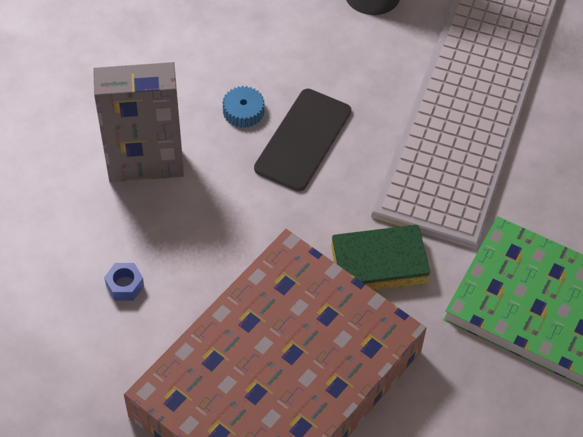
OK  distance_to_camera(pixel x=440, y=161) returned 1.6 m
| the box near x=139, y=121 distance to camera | 1.5 m |
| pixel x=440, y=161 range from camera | 1.6 m |
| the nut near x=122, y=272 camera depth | 1.5 m |
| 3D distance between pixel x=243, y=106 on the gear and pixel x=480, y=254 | 0.3 m |
